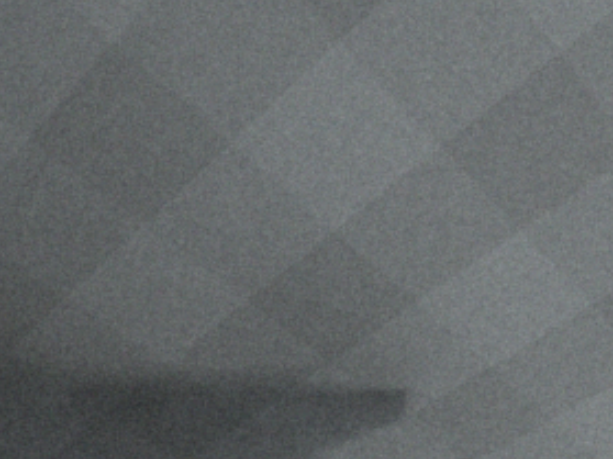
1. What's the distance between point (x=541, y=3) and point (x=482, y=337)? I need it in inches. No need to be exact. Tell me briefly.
The distance is about 3 inches.
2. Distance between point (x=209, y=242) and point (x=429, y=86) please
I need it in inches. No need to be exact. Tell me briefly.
Looks like 2 inches.
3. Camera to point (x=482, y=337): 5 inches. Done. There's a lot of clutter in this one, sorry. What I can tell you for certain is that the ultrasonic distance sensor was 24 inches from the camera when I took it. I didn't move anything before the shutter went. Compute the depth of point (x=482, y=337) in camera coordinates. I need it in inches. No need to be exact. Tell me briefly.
It's 5 inches away.
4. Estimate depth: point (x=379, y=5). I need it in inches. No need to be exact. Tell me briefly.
It's 4 inches away.
